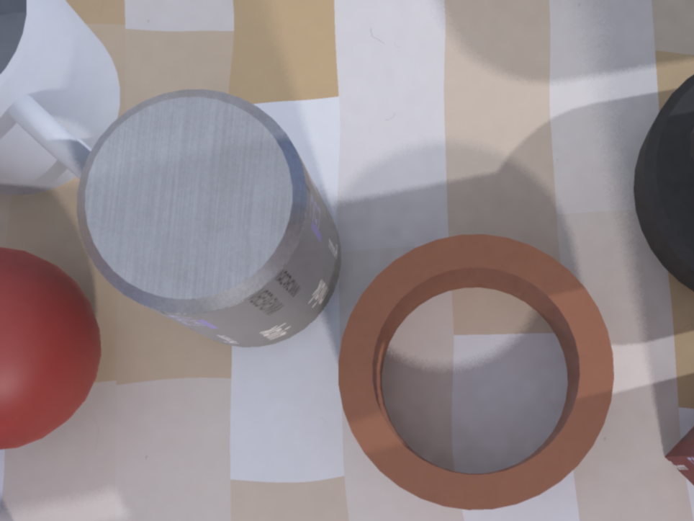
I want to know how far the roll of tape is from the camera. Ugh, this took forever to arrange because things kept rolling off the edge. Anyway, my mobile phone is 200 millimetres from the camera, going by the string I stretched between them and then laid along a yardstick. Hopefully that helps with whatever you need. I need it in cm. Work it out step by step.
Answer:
Actual size ≈ 10.1 cm
Edges: (338, 372), (613, 372)
Apparent size = 613 − 338 = 275 px
Focal length ≈ 1110 px
Distance from the camera = focal length × actual size / apparent size = 1110 × 10.1 / 275 = 40.8 cm
